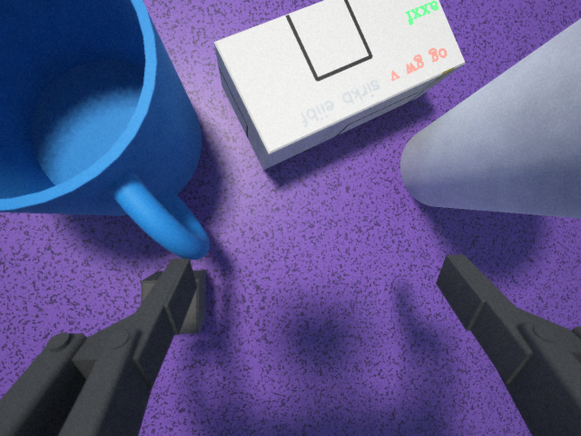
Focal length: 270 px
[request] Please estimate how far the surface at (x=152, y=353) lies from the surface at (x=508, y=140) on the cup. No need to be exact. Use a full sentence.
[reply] The vector from the surface at (x=508, y=140) on the cup to the surface at (x=152, y=353) has a length of 13 cm.
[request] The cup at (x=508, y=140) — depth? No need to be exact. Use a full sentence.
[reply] The depth of the cup at (x=508, y=140) is 10 cm.
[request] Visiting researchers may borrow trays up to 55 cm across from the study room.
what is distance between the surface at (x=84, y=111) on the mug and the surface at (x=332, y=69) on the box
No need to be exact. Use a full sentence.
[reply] The distance from the surface at (x=84, y=111) on the mug to the surface at (x=332, y=69) on the box is 13 cm.
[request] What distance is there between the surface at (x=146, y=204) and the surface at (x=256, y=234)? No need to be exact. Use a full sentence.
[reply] The straight-line distance between the surface at (x=146, y=204) and the surface at (x=256, y=234) is 8 cm.
